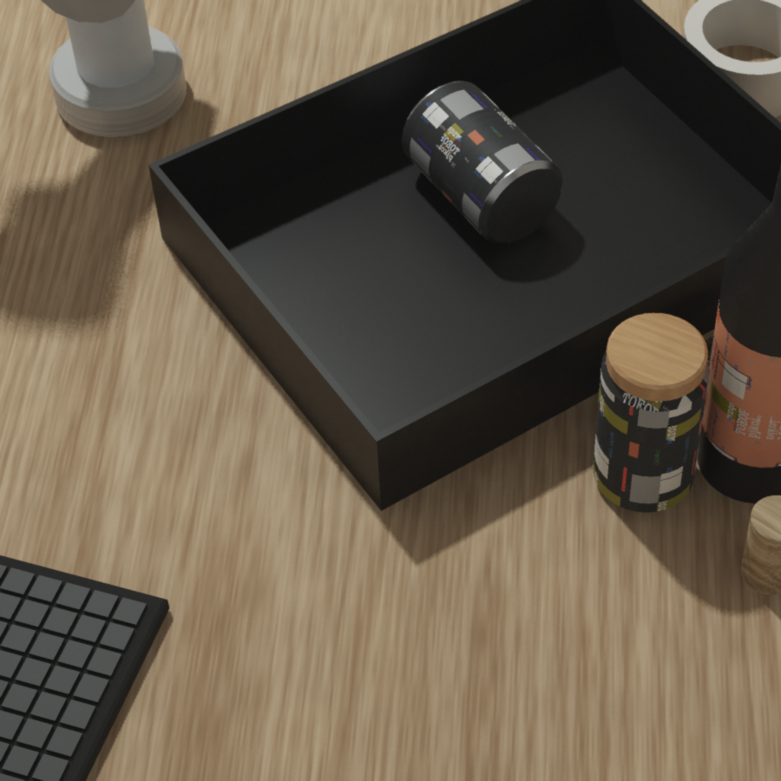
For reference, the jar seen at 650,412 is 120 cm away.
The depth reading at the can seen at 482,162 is 139.5 cm.
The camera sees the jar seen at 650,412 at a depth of 120 cm.
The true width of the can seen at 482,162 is 7.4 cm.
